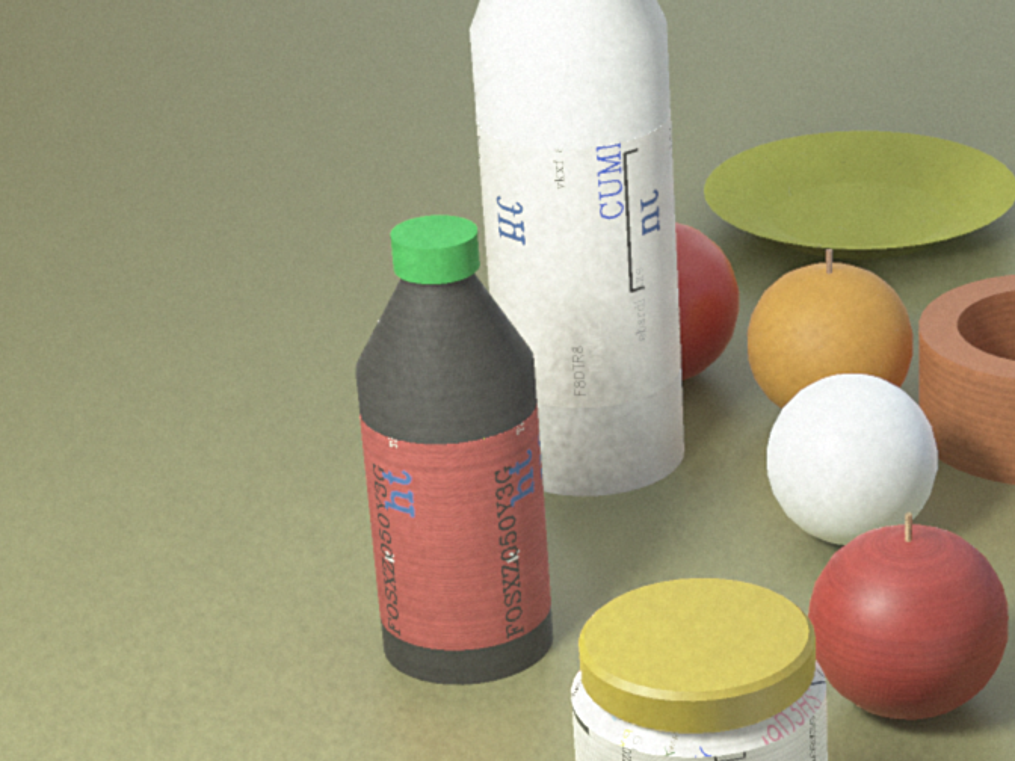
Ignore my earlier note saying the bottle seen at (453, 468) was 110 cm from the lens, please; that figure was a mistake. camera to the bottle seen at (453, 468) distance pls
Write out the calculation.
Real span ≈ 17.1 cm
Edges: (430, 217), (474, 683)
Span in the image = √((474 − 430)² + (683 − 217)²) = 468 px
Focal length ≈ 2940 px
Depth = focal length × real span ÷ span in the image = 2940 × 17.1 ÷ 468 = 107.4 cm
